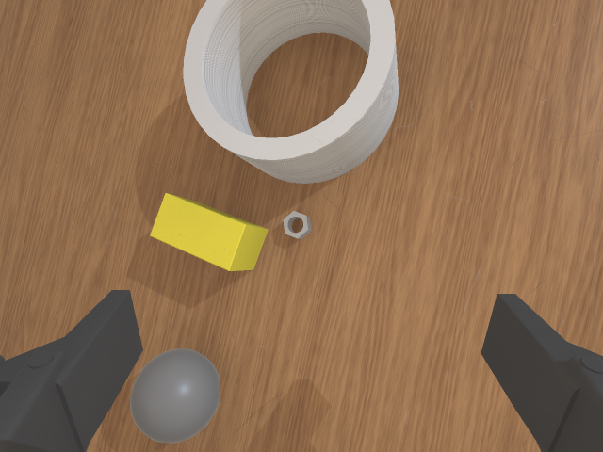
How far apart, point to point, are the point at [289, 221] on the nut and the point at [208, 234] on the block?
roughly 4.2 cm
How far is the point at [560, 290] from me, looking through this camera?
roughly 15.9 cm
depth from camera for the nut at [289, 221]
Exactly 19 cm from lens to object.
19 cm
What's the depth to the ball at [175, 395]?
roughly 16.2 cm
